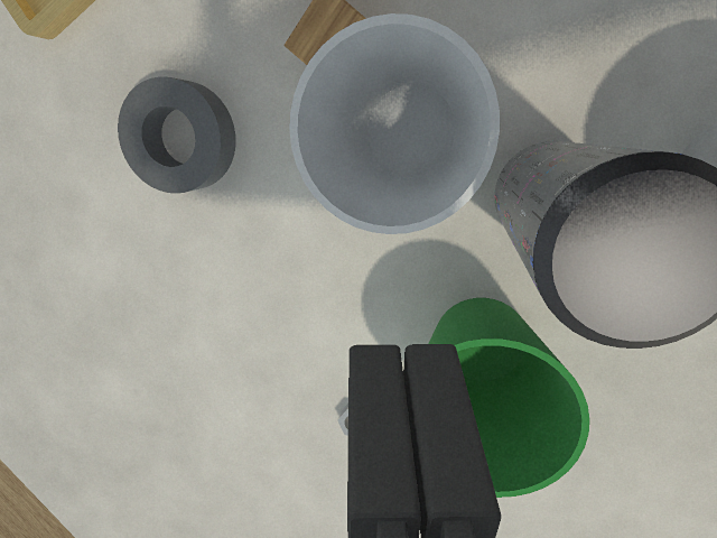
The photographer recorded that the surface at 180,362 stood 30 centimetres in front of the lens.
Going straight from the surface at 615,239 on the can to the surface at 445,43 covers 8.1 centimetres.
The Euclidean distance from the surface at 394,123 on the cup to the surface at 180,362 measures 19.8 centimetres.
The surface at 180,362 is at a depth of 30 centimetres.
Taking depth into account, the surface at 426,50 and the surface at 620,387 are 20 centimetres apart.
